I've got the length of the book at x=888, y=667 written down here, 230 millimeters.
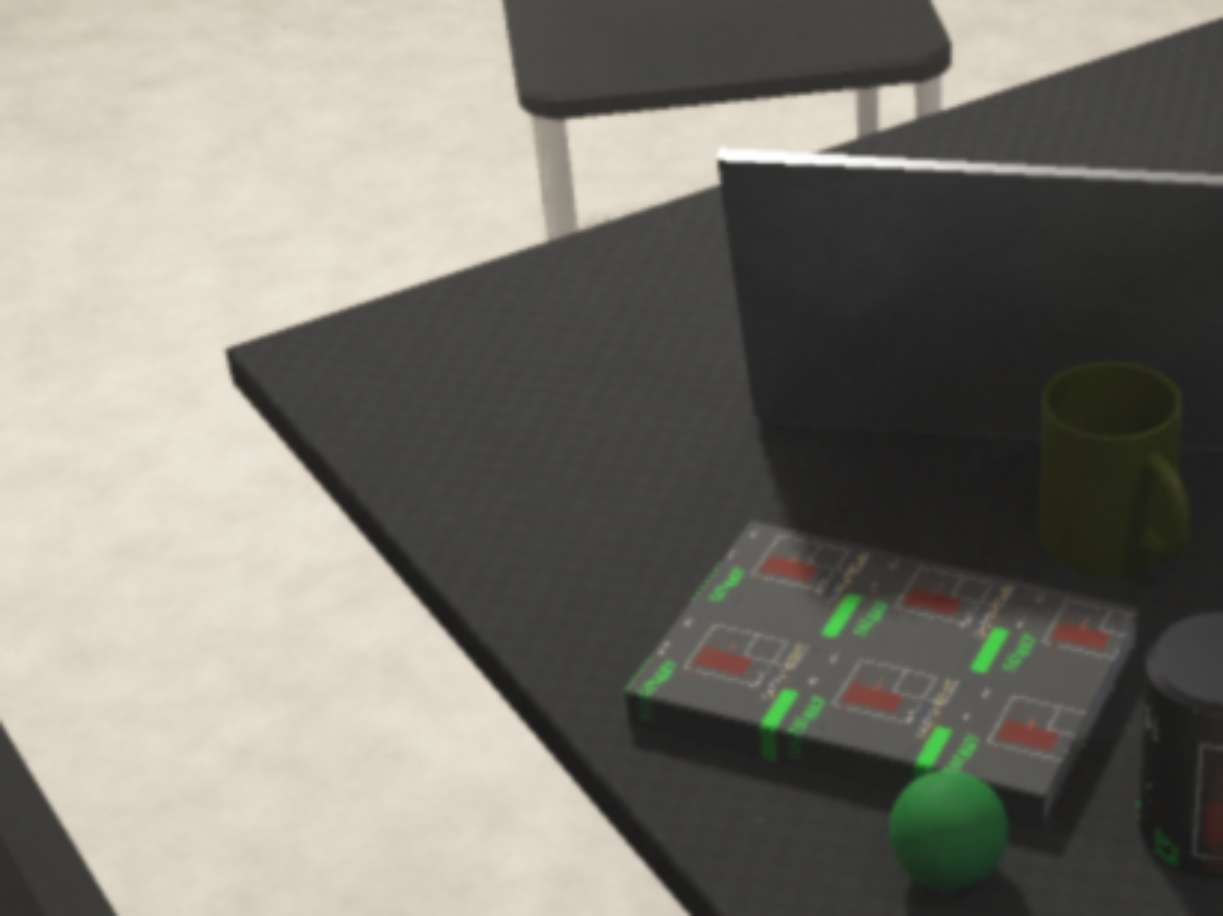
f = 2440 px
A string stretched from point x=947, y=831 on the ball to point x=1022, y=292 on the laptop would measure 364 millimeters.
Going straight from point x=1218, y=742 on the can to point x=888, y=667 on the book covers 215 millimeters.
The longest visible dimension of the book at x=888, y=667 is 230 millimeters.
